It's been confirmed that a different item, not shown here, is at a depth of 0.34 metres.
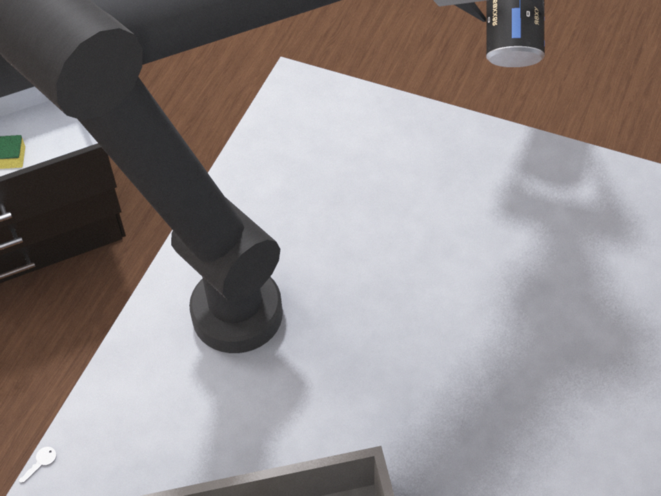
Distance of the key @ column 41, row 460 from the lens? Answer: about 1.35 metres
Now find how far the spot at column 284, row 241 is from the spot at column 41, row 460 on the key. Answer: about 0.41 metres
